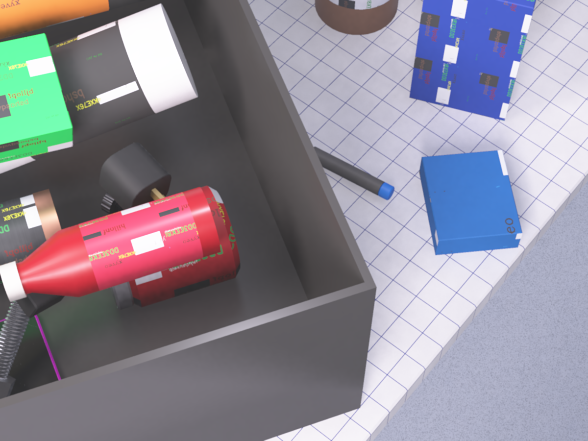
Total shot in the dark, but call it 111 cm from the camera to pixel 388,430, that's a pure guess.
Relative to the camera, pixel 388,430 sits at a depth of 181 cm.
